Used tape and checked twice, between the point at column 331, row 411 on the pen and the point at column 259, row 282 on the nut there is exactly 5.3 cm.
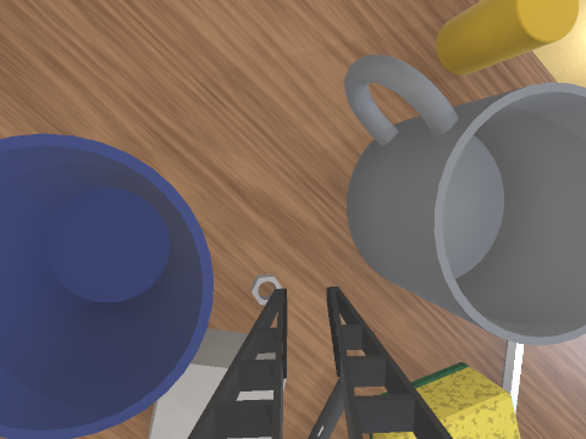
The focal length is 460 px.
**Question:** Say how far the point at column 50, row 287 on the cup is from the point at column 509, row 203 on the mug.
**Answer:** 15.6 cm

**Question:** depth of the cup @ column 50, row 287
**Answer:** 13.5 cm

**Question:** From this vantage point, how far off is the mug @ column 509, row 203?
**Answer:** 17 cm

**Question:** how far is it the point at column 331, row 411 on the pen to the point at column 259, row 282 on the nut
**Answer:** 5.3 cm

